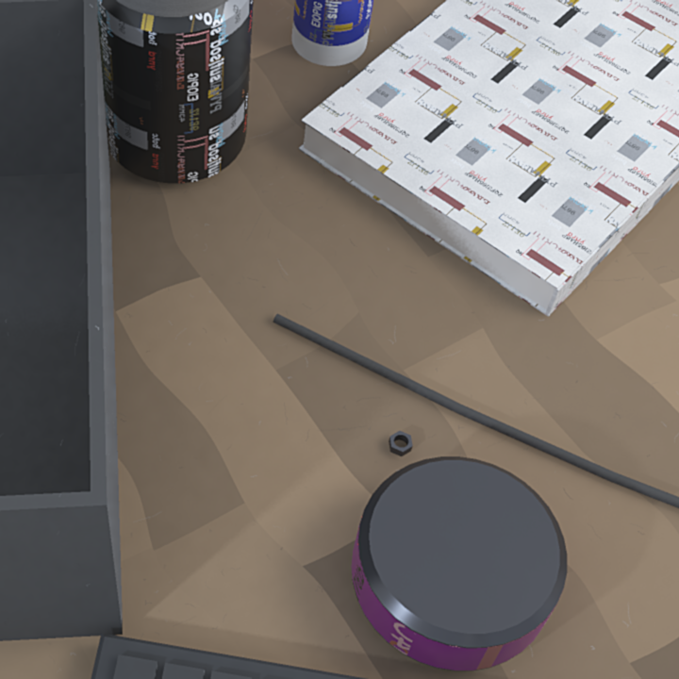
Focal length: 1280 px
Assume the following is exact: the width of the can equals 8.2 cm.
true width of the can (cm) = 8.2
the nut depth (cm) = 58
